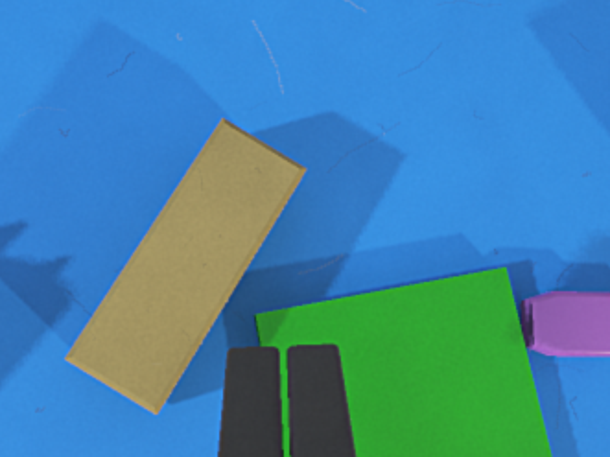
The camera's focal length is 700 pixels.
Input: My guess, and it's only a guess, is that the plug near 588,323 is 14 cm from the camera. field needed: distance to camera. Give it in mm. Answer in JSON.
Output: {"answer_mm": 166}
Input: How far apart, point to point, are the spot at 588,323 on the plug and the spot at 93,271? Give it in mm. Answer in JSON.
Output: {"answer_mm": 116}
